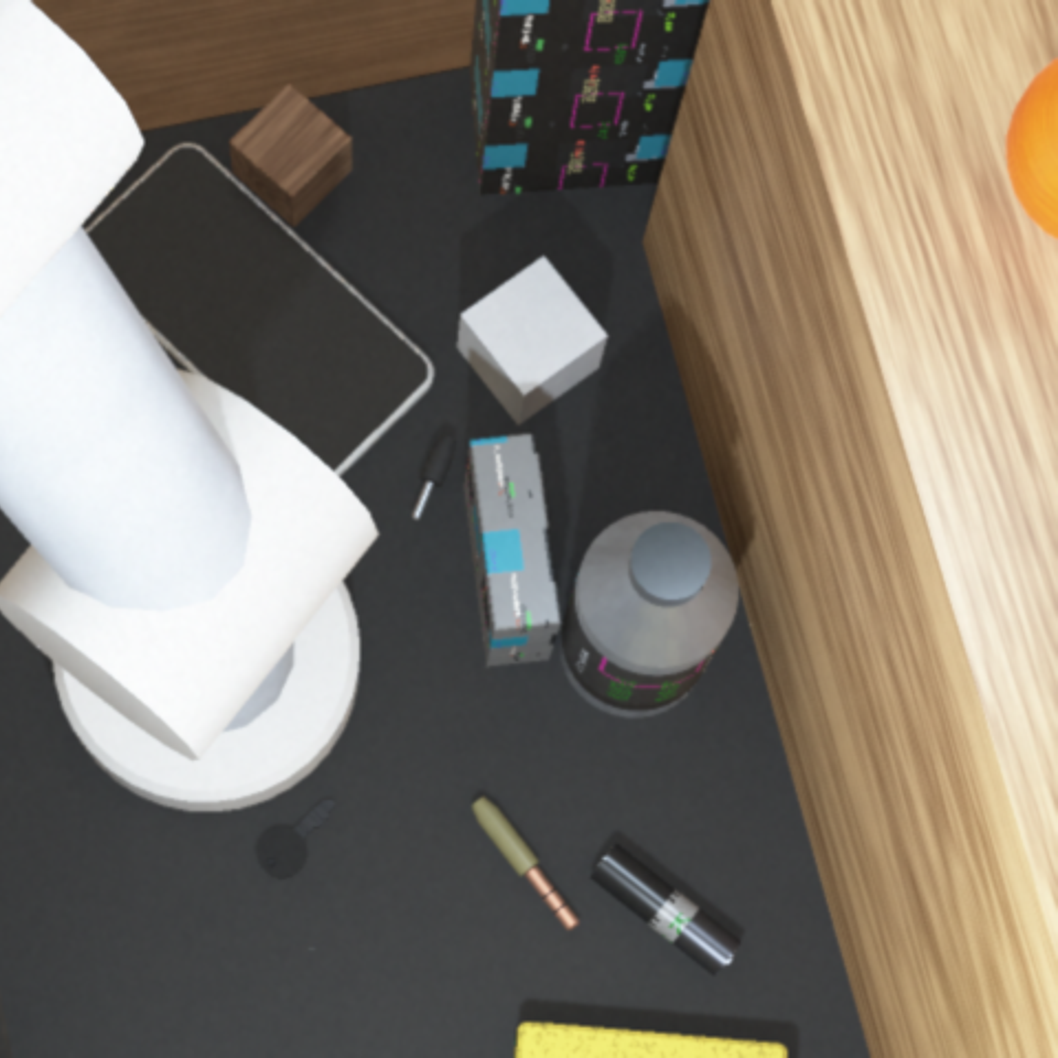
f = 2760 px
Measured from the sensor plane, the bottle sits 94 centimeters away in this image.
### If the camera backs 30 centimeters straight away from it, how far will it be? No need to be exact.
124 centimeters

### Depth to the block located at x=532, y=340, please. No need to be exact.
104 centimeters

